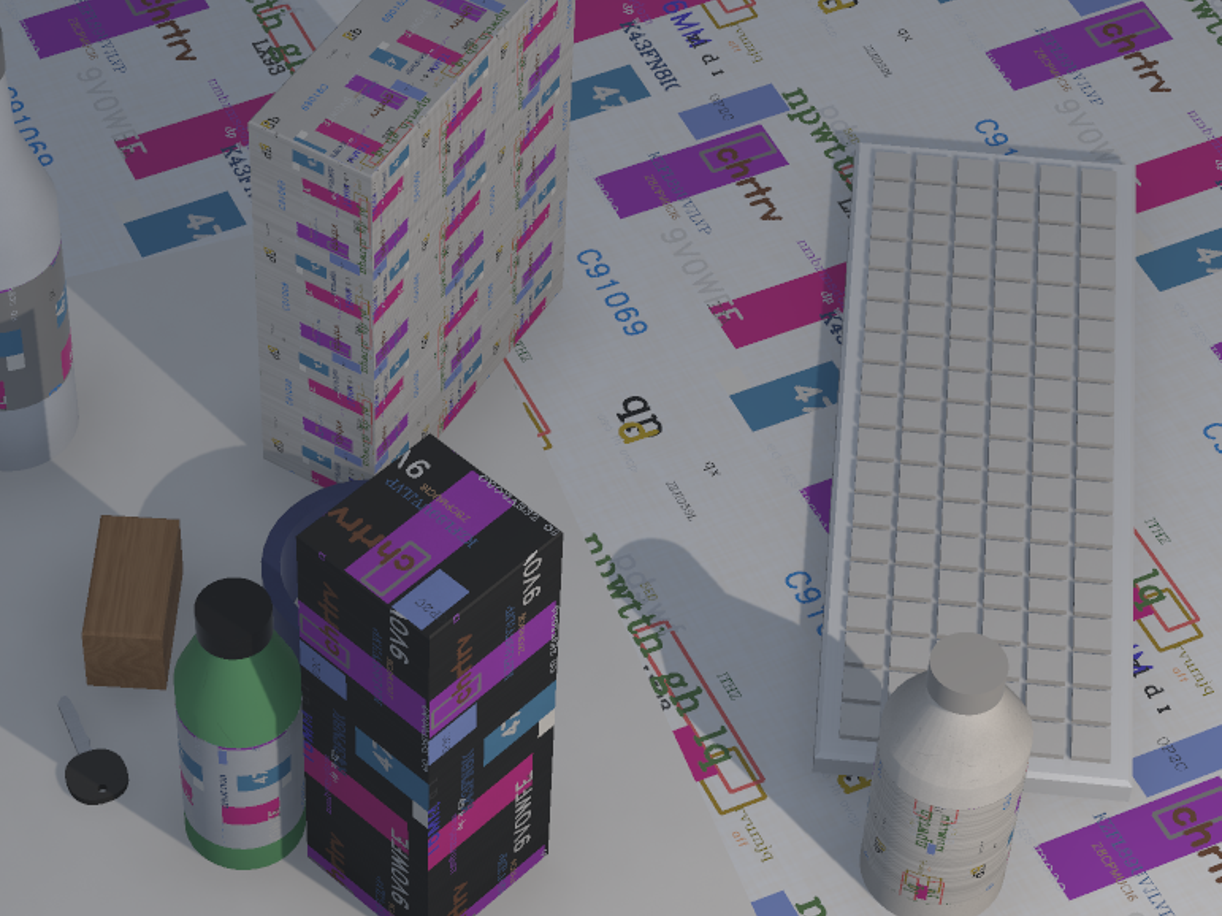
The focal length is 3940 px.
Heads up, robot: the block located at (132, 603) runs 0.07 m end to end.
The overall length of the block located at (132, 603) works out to 0.07 m.
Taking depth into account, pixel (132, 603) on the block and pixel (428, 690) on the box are 0.23 m apart.
